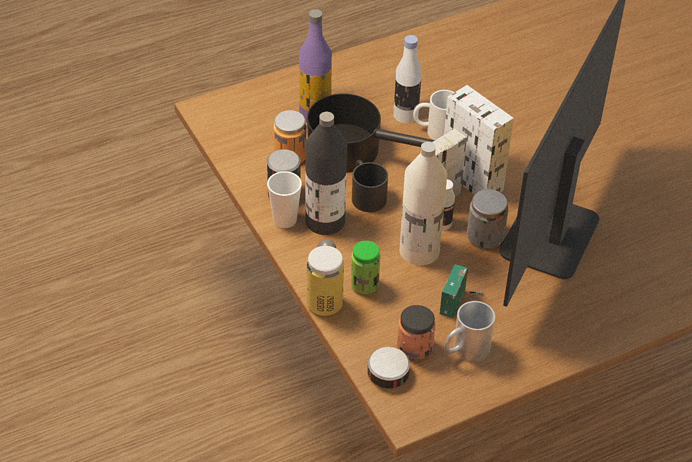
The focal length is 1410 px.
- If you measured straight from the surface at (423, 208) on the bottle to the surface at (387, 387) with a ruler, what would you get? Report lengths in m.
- 0.38 m
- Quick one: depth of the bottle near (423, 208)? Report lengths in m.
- 2.93 m
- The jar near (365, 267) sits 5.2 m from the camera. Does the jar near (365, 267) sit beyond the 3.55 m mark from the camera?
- yes
